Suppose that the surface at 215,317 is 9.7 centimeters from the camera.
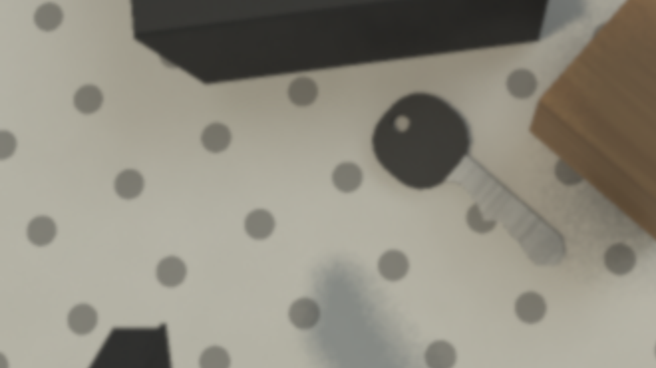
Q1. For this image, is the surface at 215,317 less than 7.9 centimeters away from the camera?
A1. no

